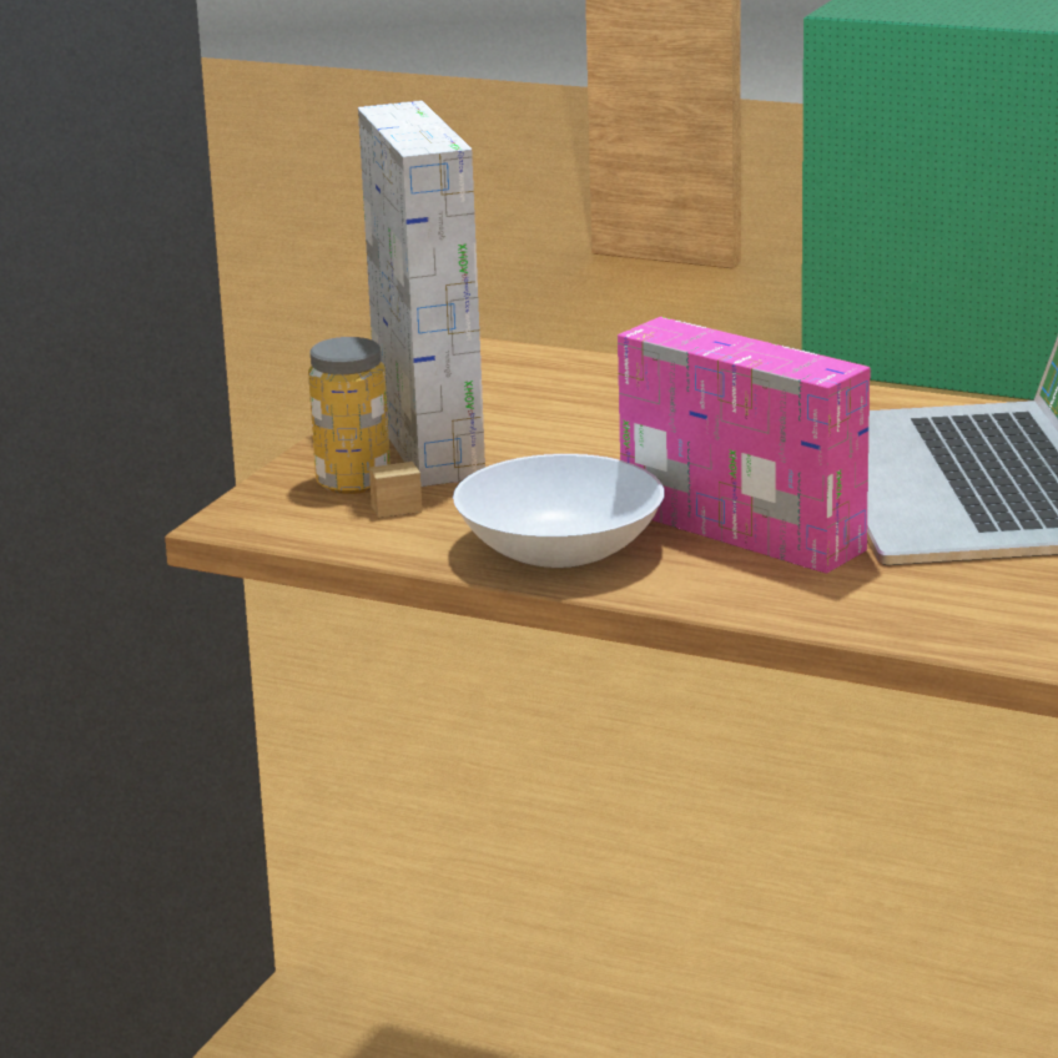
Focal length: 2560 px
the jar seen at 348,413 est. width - 0.07 m
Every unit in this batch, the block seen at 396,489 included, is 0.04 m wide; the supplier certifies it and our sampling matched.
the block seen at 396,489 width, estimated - 0.04 m
